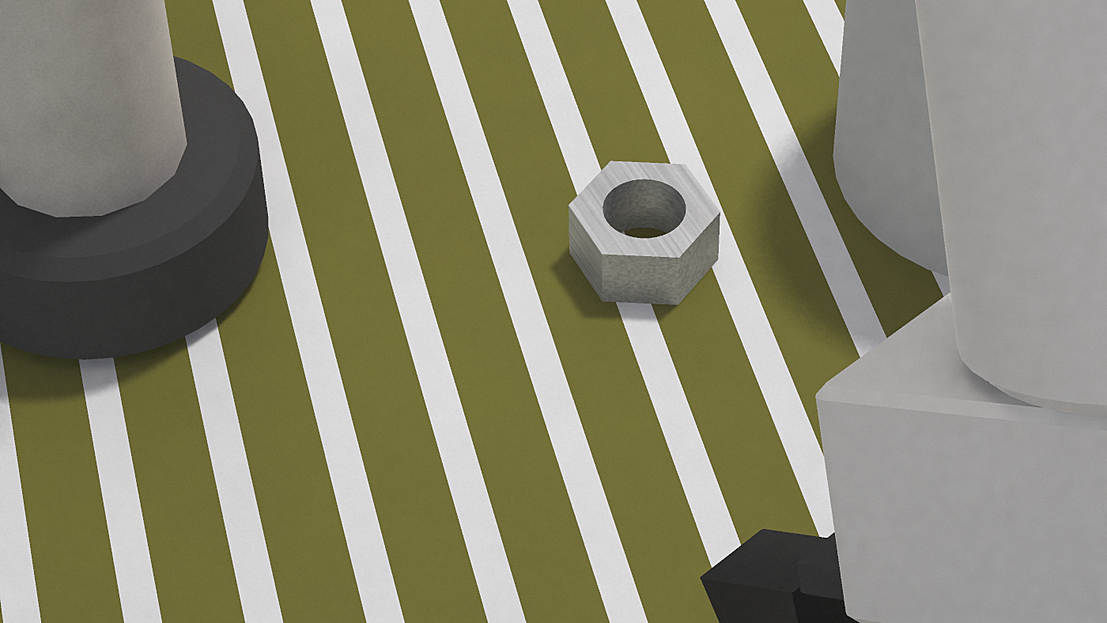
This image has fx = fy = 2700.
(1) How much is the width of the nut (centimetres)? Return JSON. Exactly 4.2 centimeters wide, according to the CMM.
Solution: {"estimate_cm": 4.2}
